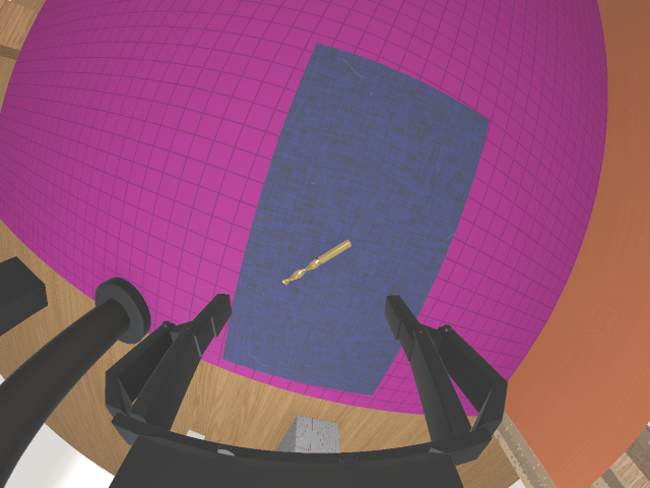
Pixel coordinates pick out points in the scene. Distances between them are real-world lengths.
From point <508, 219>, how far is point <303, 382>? 32 cm
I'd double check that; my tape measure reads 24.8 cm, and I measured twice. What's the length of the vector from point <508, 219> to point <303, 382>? 24.8 cm
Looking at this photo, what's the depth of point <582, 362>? 19.8 cm
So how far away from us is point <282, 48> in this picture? 15.4 cm
